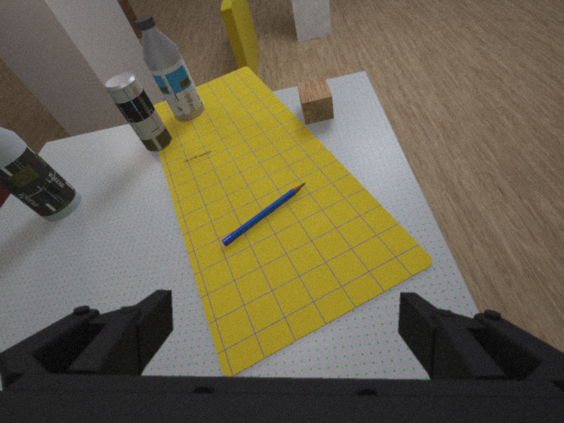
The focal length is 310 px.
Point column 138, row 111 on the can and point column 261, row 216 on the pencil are 0.3 m apart.
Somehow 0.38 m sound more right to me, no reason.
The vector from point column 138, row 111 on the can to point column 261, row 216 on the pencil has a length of 0.3 m.
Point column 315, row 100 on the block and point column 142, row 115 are 0.3 m apart.
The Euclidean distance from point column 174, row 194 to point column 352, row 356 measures 0.36 m.
